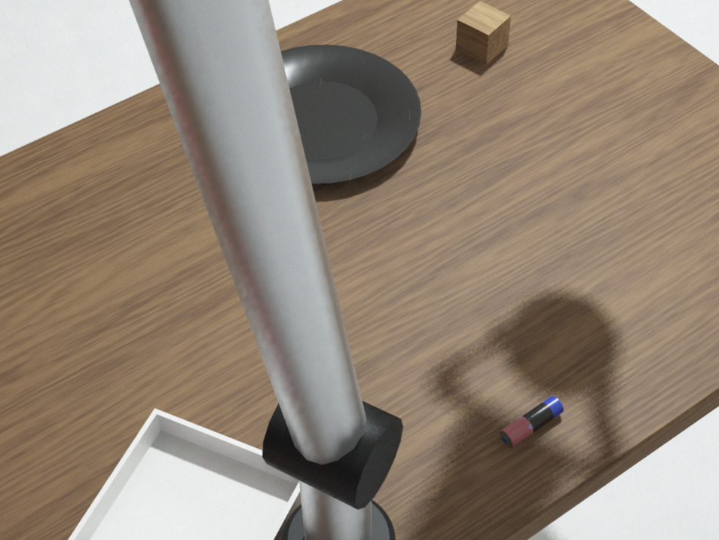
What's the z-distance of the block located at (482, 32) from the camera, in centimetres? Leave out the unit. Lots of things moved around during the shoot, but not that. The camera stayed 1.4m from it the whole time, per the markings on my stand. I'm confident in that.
140
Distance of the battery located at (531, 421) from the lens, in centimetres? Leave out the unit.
109.7
